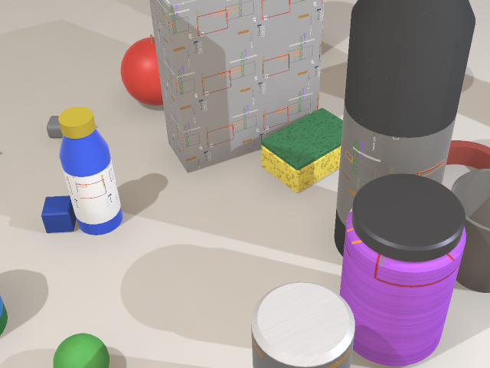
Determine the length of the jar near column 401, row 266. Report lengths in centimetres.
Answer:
It's 15.2 centimeters long.
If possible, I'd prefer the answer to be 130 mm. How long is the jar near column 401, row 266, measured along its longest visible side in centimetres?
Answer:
15.2 centimeters or so.
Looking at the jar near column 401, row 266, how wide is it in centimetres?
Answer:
Probably around 8.2 centimeters.
